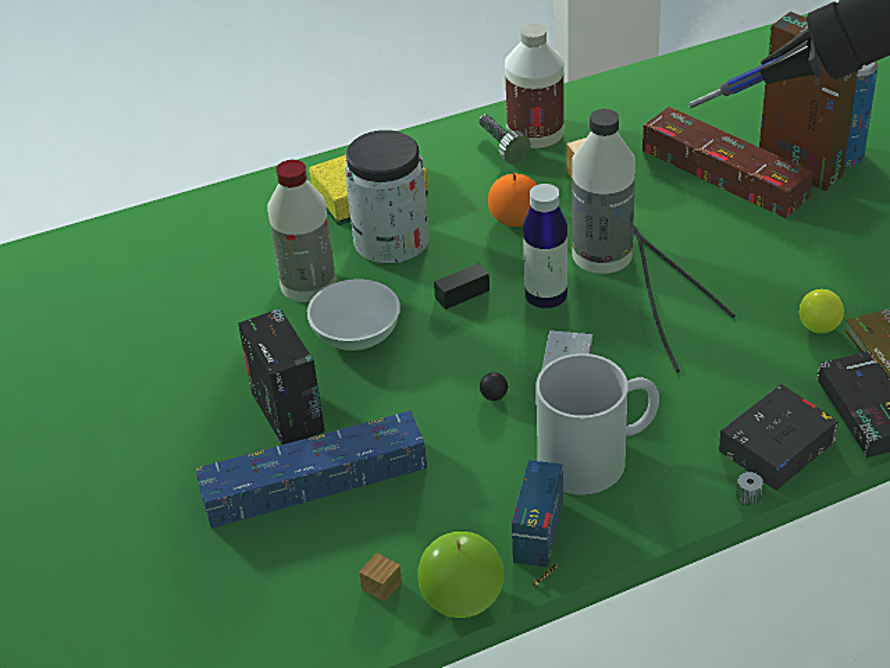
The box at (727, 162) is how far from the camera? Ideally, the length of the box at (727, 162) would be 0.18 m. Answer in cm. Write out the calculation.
True size: about 21.3 cm
Opposite edges: (646, 122), (807, 199)
Size in pixels = sqrt((807 - 646)^2 + (199 - 122)^2) = 178 px
Focal length: about 1570 px
Depth = focal length * true size / size in pixels = 1570 * 21.3 / 178 = 187.9 cm
